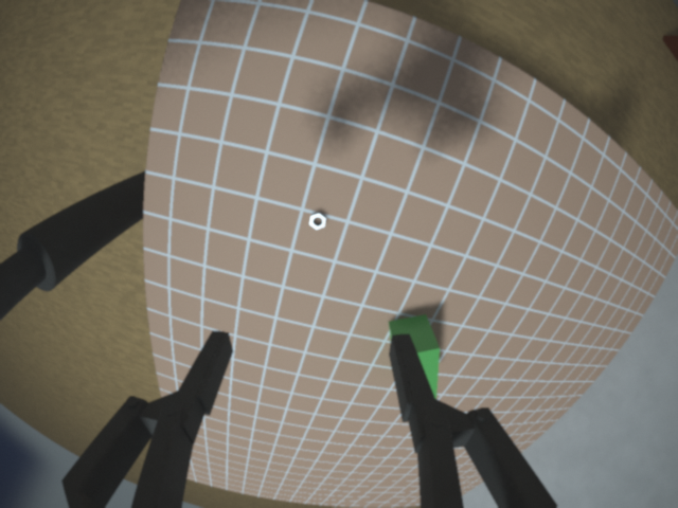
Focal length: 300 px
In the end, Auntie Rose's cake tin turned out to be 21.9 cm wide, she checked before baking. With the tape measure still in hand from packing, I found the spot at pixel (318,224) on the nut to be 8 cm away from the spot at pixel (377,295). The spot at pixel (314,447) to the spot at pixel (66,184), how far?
116.9 cm
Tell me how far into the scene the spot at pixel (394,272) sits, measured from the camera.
24.1 cm
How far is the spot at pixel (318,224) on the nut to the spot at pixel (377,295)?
8 cm
